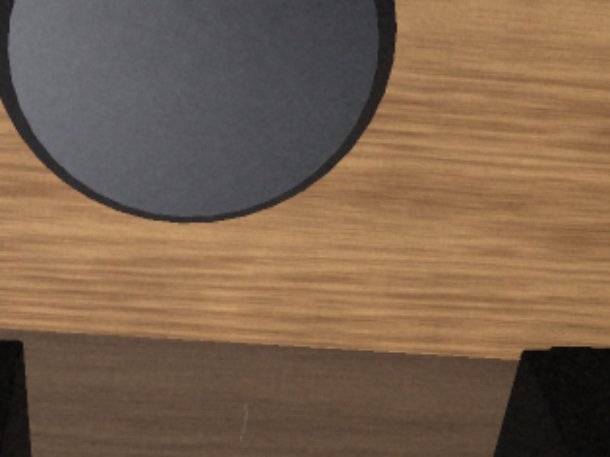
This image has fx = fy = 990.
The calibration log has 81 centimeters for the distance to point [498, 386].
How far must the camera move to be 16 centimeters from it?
65 centimeters

